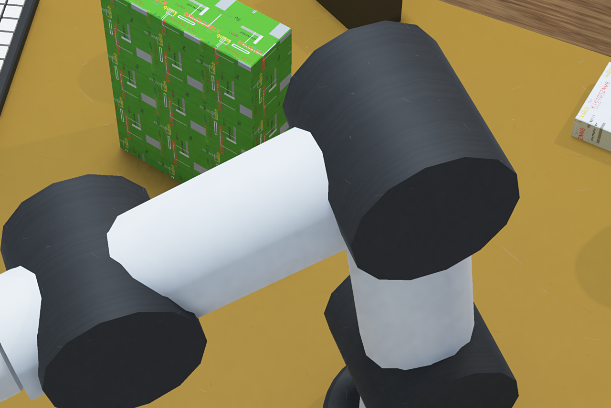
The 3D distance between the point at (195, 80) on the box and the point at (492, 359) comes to 361mm.
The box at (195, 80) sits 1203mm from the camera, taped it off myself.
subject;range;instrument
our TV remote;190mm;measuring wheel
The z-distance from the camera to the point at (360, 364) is 1042mm.
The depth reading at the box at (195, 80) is 1203mm.
